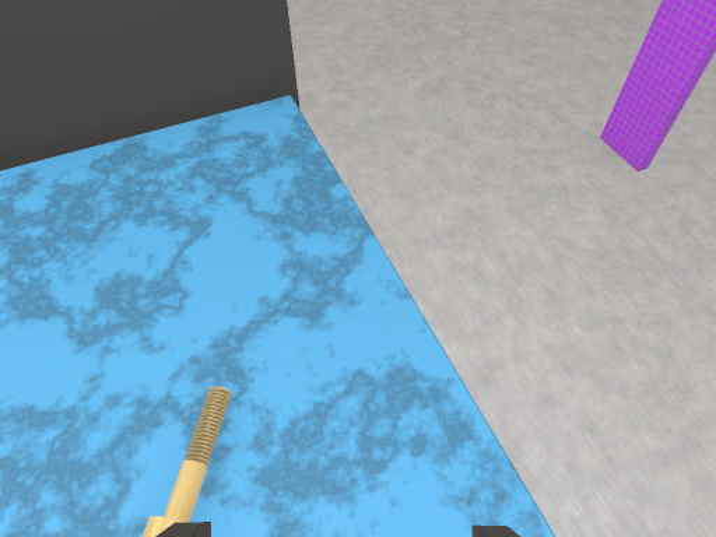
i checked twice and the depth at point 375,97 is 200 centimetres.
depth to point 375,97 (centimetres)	200
